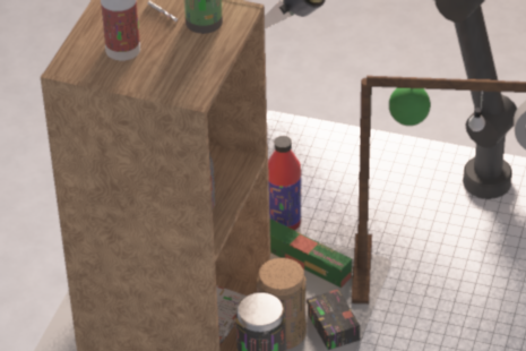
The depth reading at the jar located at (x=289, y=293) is 3 m.
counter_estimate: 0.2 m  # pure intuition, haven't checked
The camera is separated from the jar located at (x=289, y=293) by 3 m.
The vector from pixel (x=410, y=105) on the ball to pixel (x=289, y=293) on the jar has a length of 0.4 m.
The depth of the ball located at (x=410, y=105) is 3 m.
